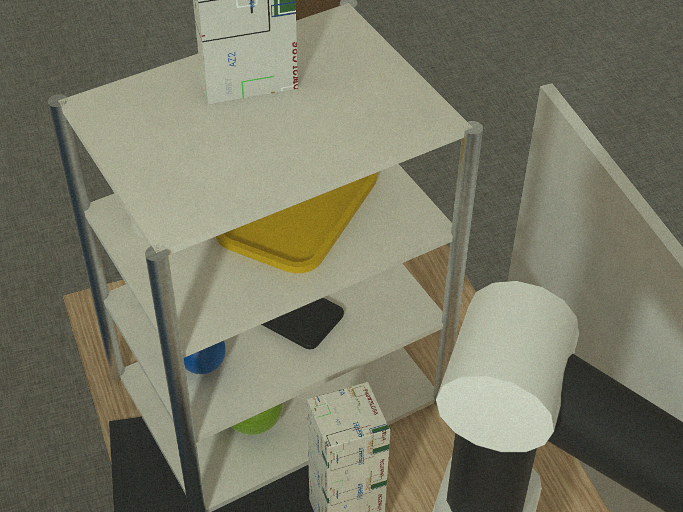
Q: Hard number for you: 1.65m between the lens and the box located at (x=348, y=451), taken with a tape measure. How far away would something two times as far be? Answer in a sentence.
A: That comes to 3.3m.
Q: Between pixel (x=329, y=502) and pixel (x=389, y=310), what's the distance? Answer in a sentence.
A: The 3D distance between pixel (x=329, y=502) and pixel (x=389, y=310) comes to 0.33m.
